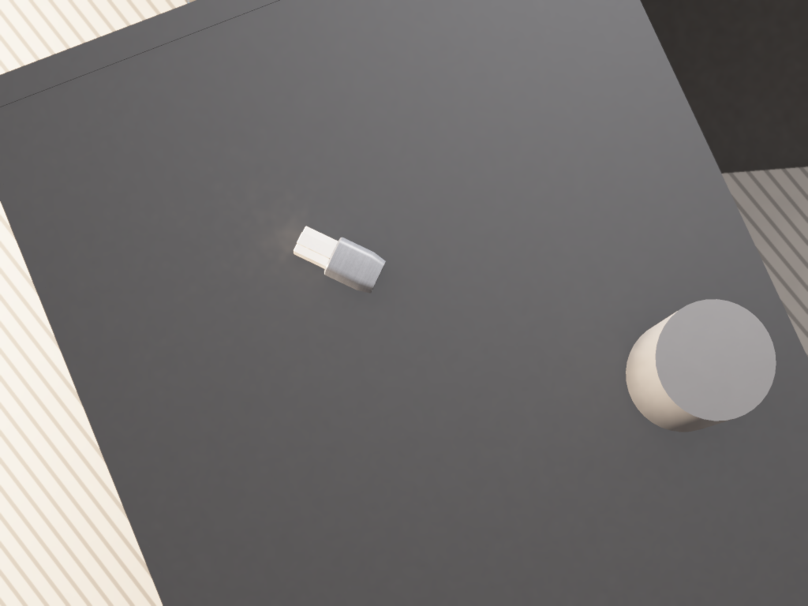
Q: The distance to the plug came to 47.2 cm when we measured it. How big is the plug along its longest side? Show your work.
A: Depth ≈ 47.2 cm, as given
Opposite edges: (298, 239), (378, 277)
Apparent size = √((378 − 298)² + (277 − 239)²) = 89 px
Focal length ≈ 1510 px
Real size = depth × apparent size ÷ focal length = 47.2 × 89 ÷ 1510 = 2.8 cm
